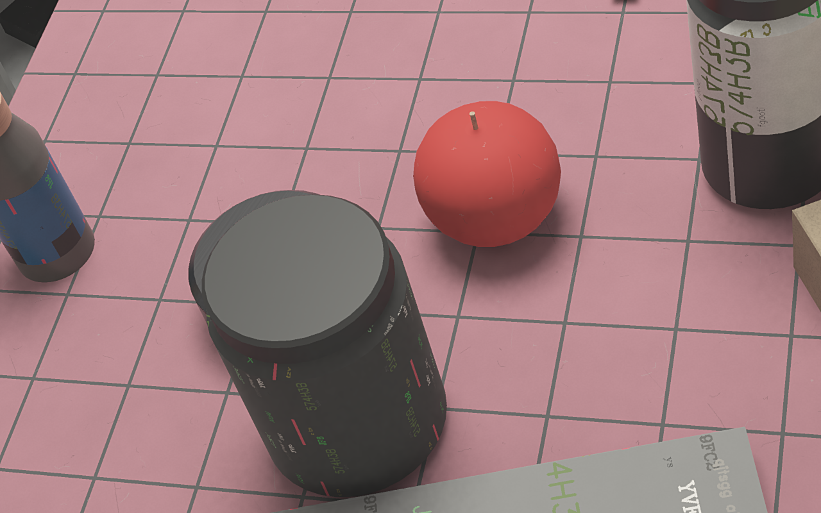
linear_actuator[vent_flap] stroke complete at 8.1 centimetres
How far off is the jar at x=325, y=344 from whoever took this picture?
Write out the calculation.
Real size ≈ 8.3 cm
Opposite edges: (231, 377), (419, 315)
Size in the image = √((419 − 231)² + (377 − 315)²) = 198 px
Focal length ≈ 1640 px
Depth = focal length × real size / size in the image = 1640 × 8.3 / 198 = 68.7 cm
